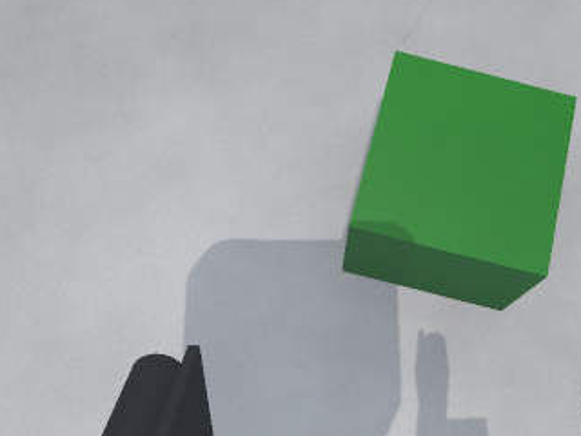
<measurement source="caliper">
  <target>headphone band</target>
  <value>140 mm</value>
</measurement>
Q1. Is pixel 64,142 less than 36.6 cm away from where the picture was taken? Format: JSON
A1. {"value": true}

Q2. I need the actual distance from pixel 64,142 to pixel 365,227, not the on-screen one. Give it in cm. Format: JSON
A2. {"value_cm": 9.1}

